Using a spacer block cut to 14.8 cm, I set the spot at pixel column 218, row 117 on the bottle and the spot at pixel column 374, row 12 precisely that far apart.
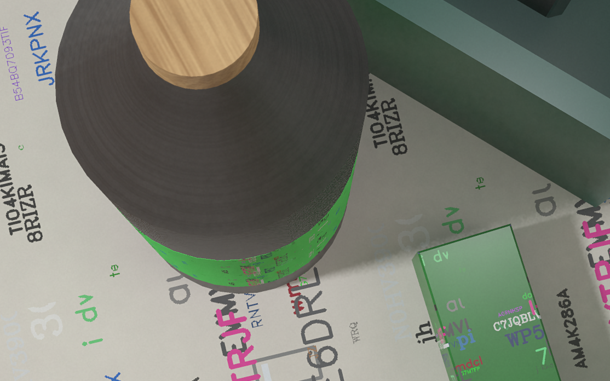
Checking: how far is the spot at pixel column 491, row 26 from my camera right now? It's 53.9 cm away.
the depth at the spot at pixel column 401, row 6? The depth is 44.9 cm.
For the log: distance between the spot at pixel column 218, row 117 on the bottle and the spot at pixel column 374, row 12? It's 14.8 cm.
